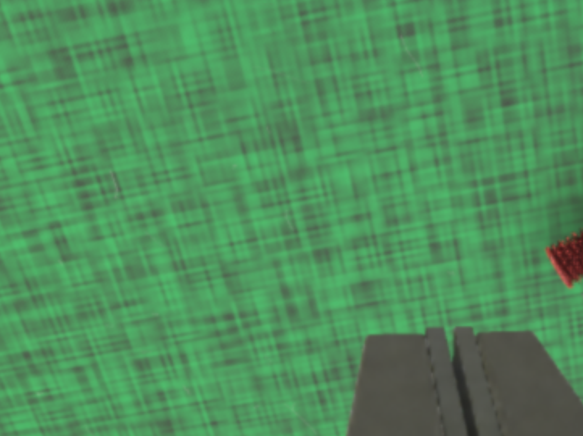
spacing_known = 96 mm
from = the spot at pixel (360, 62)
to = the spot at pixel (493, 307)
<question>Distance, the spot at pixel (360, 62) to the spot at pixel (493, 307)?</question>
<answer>96 mm</answer>
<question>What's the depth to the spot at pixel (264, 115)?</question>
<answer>About 291 mm</answer>
